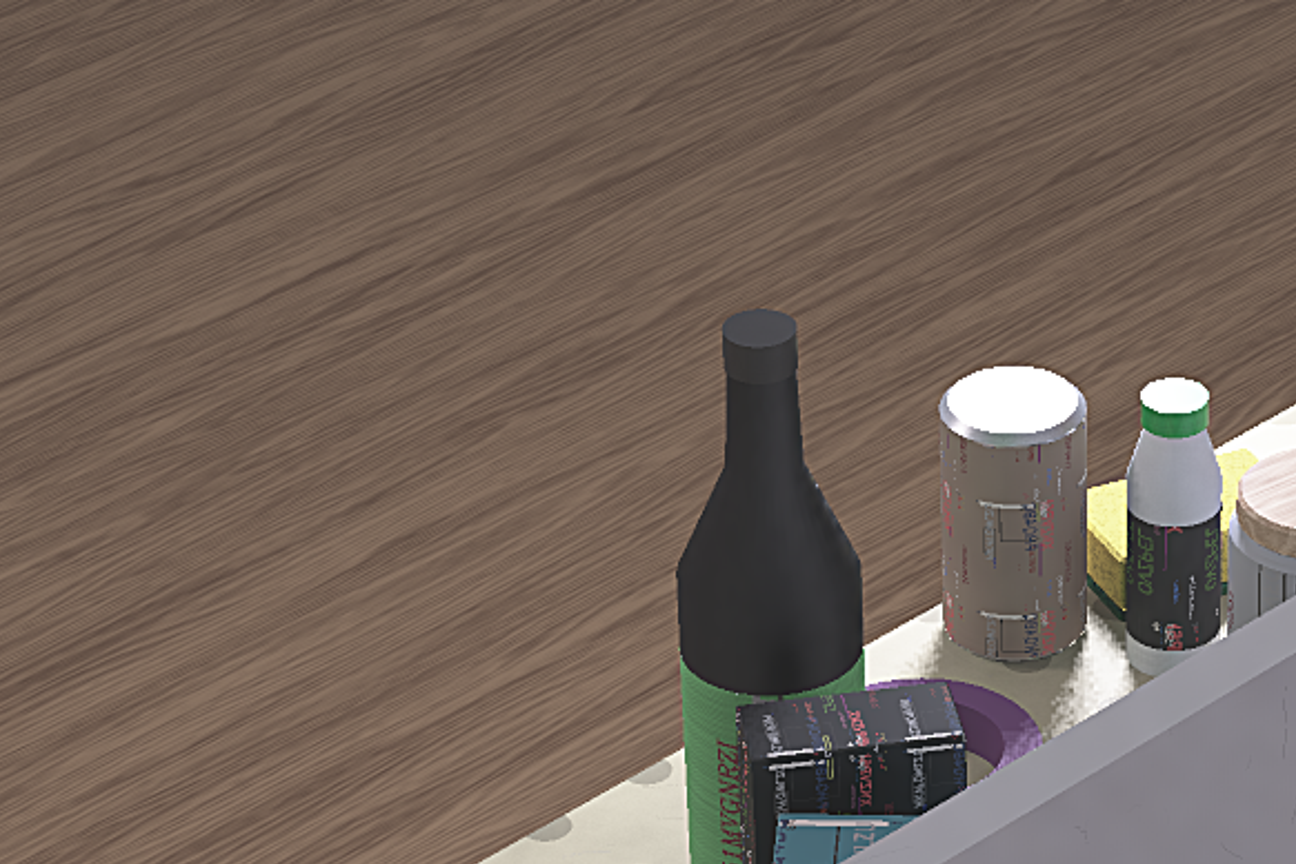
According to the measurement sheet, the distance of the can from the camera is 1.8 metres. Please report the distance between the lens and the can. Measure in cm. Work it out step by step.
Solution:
Distance ≈ 180.0 cm, as given
No estimate is needed, so the answer is 180.0 cm.
